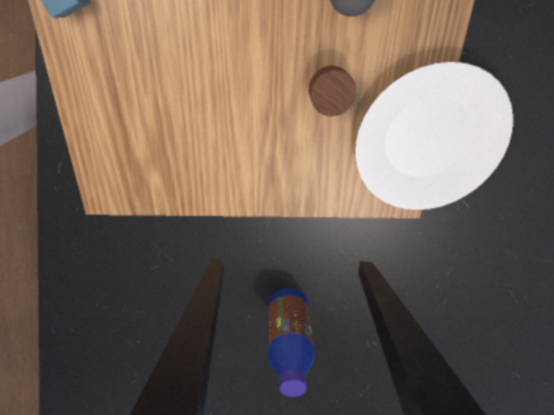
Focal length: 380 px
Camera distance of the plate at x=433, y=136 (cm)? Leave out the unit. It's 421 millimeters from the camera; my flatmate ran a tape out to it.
42.1
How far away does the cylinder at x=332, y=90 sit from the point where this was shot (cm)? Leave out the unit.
37.4
